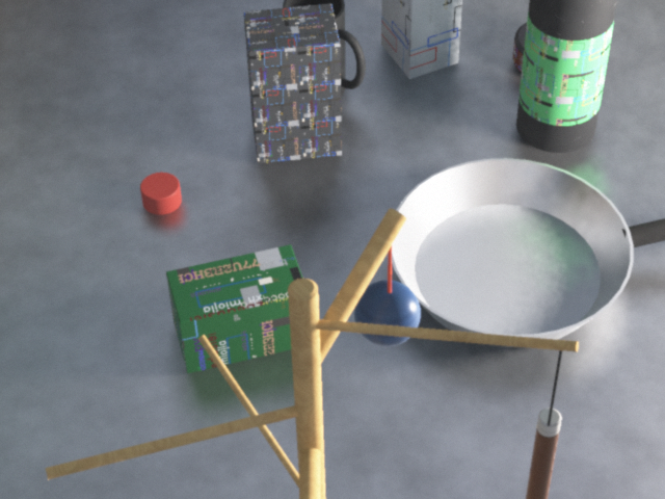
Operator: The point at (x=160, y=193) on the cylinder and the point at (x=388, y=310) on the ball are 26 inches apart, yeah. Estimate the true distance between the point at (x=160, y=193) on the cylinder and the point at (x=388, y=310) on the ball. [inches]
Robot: 26 inches
